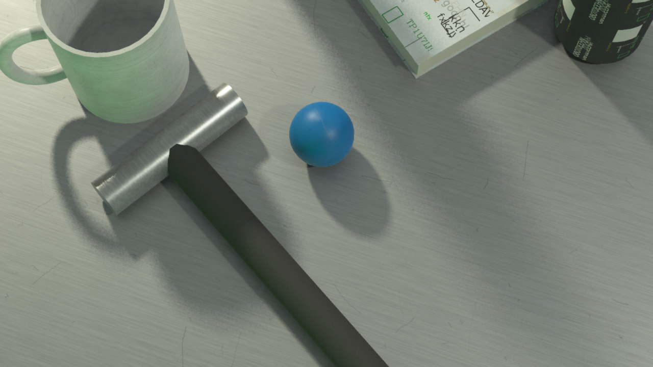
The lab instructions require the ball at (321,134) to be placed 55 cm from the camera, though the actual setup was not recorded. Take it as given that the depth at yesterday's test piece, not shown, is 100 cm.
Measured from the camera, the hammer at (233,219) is 71 cm away.
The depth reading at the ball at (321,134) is 72 cm.
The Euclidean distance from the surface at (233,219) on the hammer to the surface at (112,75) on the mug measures 12 cm.
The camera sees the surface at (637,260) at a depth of 73 cm.
